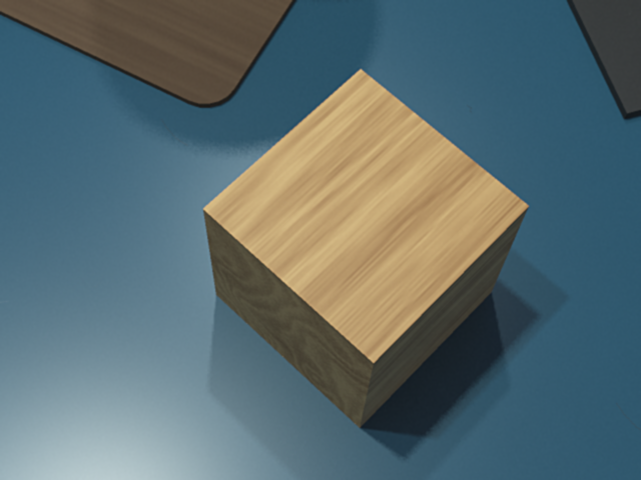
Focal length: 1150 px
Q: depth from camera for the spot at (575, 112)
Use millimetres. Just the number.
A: 359
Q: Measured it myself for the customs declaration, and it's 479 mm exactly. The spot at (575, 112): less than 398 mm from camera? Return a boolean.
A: False
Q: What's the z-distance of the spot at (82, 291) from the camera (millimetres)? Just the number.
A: 440
